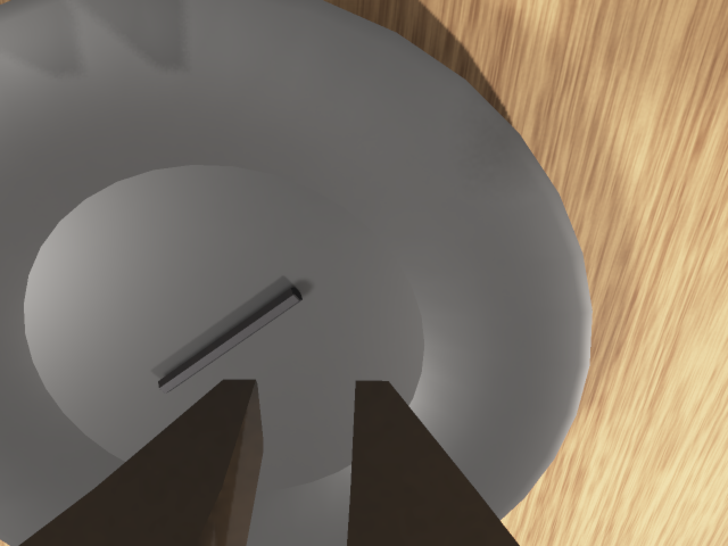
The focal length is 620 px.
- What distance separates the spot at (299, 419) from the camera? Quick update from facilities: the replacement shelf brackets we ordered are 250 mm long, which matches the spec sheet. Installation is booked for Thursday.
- 183 mm.
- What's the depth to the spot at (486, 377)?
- 167 mm.
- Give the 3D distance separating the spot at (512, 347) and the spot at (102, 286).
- 107 mm.
